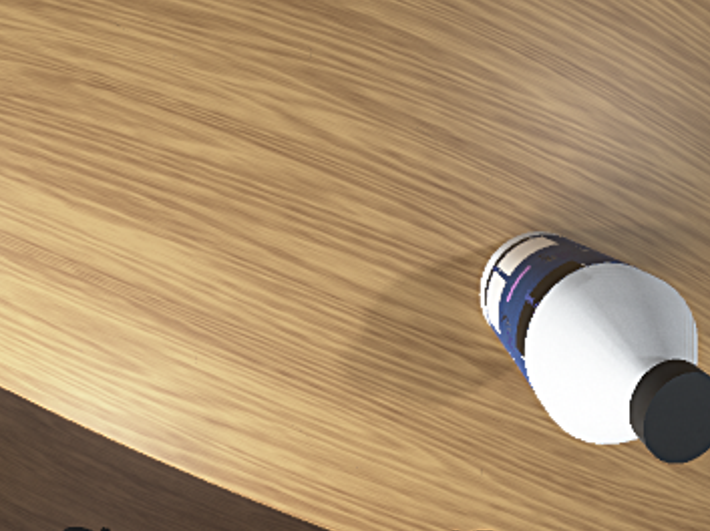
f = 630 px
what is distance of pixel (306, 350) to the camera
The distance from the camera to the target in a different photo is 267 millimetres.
372 millimetres
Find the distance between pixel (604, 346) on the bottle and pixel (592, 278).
31 millimetres
